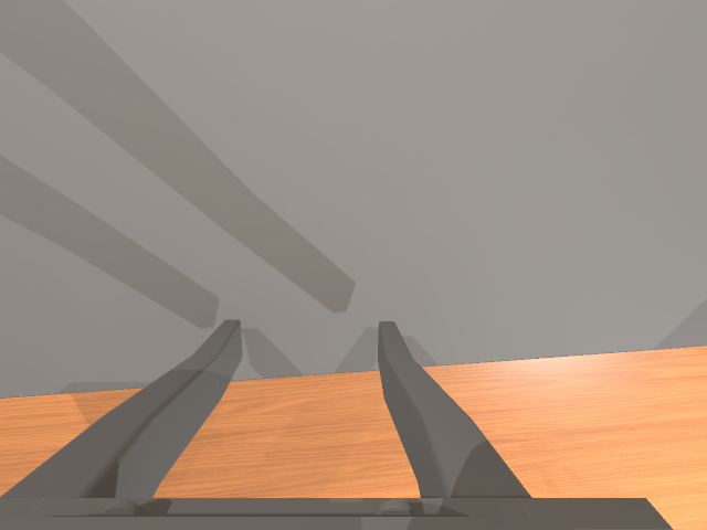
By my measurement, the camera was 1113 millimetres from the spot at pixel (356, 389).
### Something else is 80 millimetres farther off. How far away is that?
That comes to 1193 millimetres.

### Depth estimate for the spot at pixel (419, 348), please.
The camera is 142 millimetres from the spot at pixel (419, 348).

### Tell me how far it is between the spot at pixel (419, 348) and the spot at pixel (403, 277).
I get 29 millimetres.

